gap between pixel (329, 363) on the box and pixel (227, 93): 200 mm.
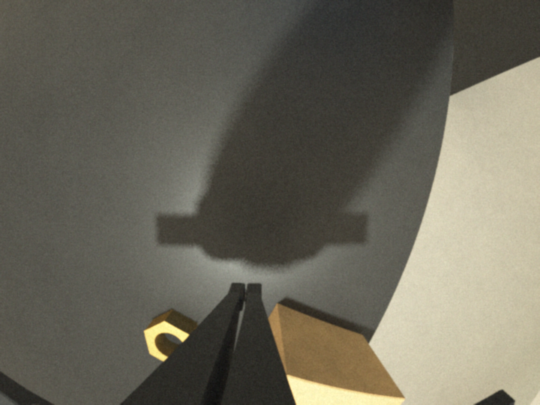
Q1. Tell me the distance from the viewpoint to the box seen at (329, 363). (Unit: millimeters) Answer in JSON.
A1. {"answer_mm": 130}

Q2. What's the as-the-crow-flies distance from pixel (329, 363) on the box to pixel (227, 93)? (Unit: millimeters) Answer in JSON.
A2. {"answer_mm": 200}

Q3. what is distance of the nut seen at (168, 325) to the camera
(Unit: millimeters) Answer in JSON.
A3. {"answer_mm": 168}

